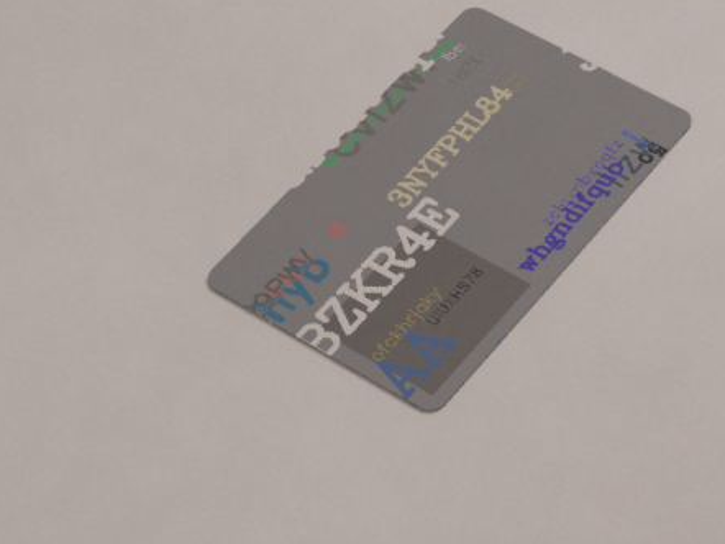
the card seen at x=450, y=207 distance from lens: 55.7 centimetres
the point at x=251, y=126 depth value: 57.4 centimetres
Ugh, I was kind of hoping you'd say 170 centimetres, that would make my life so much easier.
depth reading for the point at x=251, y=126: 57.4 centimetres
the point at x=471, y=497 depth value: 51.7 centimetres
